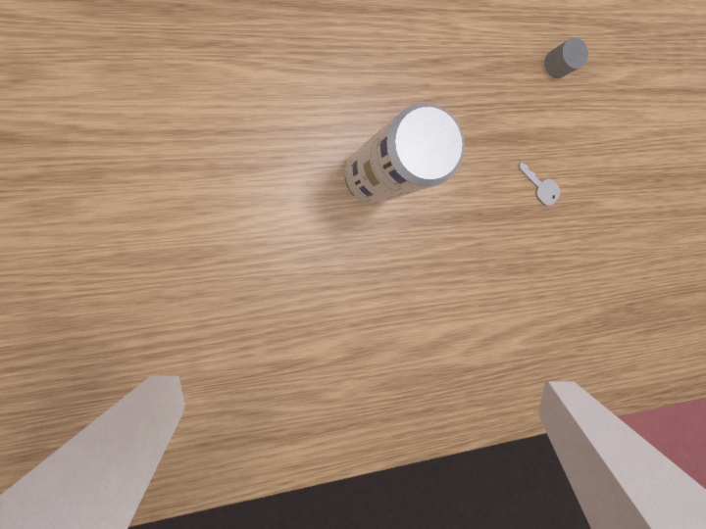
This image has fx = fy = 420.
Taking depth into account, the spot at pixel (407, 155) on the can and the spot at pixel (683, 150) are 16 in apart.
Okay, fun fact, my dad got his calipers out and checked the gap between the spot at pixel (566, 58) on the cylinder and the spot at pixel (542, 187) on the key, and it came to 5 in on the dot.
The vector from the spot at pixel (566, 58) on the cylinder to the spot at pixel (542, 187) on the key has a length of 5 in.
